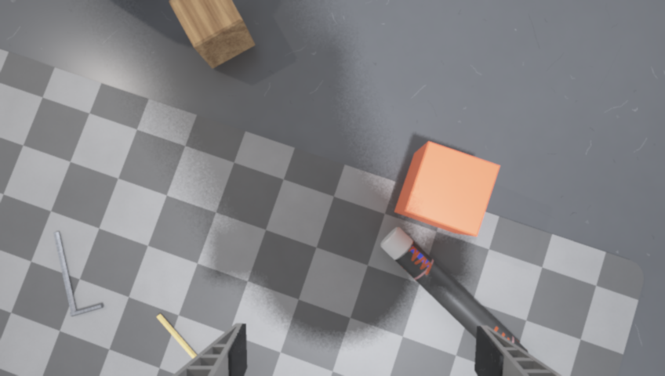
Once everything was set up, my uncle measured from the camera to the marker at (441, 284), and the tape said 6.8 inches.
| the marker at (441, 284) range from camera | 6.8 inches. |
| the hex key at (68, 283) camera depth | 7.4 inches. |
